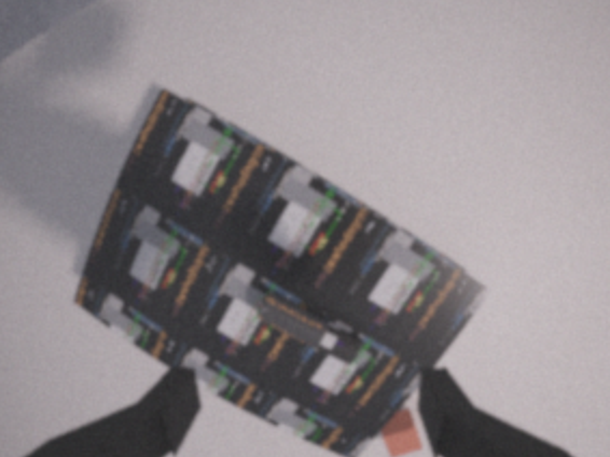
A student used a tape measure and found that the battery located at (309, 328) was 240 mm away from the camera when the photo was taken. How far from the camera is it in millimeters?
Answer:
240 mm.
